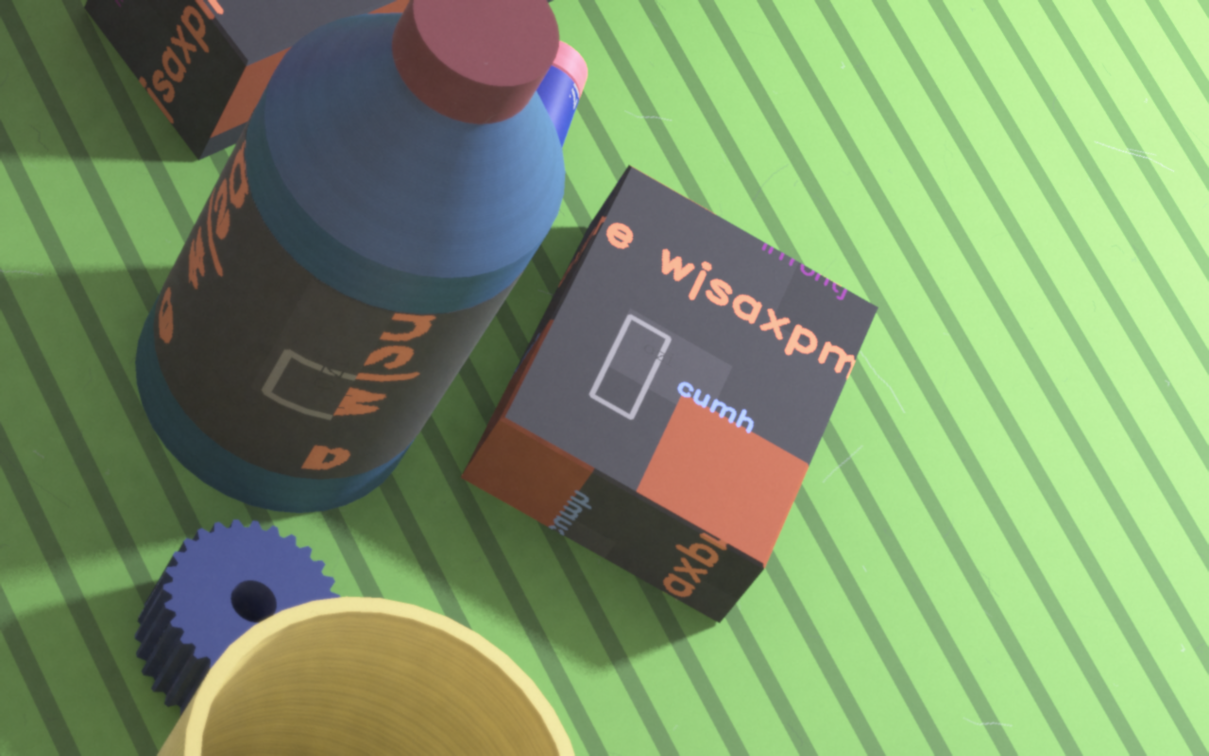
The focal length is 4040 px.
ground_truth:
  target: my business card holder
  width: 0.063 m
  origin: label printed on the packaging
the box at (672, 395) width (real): 0.067 m
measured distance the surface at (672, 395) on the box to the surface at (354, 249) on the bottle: 0.121 m
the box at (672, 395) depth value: 0.892 m
